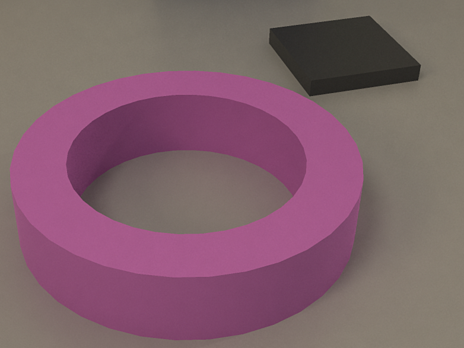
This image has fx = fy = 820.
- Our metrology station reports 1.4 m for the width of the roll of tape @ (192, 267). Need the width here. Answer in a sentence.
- About 0.102 m, going by the photo. Is 1.4 m a typo?
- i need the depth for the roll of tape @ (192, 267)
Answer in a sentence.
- I'd estimate 0.218 m.
